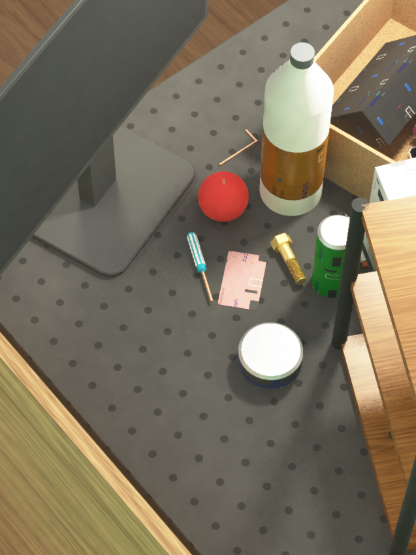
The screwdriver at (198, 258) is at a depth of 2.23 m.
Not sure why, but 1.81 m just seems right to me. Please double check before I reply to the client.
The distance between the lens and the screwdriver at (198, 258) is 2.23 m.
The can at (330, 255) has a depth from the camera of 2.12 m.
